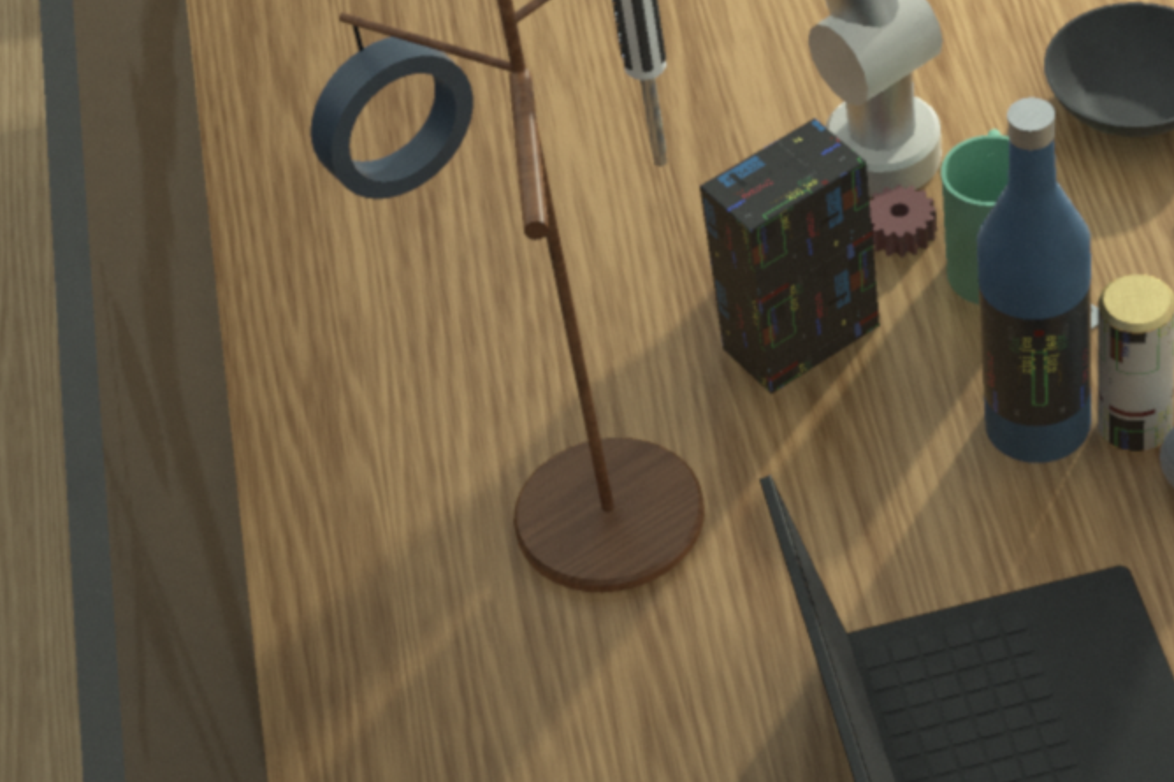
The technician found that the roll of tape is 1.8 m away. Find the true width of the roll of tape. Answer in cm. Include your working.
Depth = 180.0 cm (your figure)
Endpoints: (333, 175), (450, 58)
Size in the image = sqrt((450 - 333)^2 + (175 - 58)^2) = 165 px
Focal length ≈ 2940 px
True size = depth * size in the image / focal length = 180.0 * 165 / 2940 = 10.1 cm
